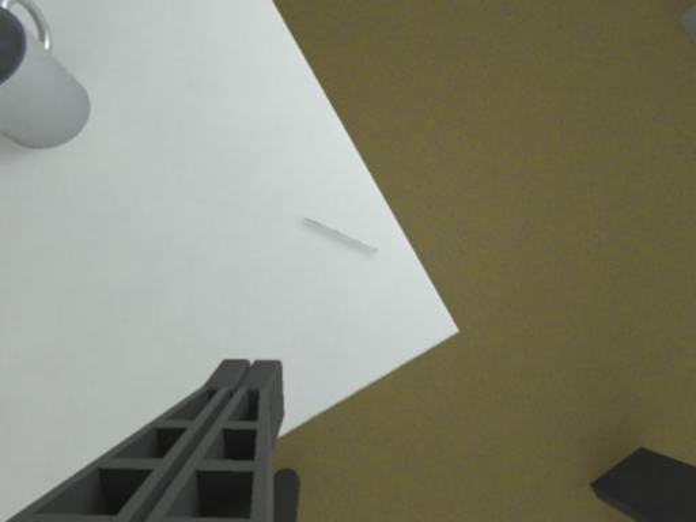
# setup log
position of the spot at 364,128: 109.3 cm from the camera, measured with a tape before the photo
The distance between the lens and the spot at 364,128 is 109.3 cm.
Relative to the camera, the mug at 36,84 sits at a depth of 24 cm.
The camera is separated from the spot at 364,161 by 107.3 cm.
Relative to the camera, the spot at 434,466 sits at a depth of 93.3 cm.
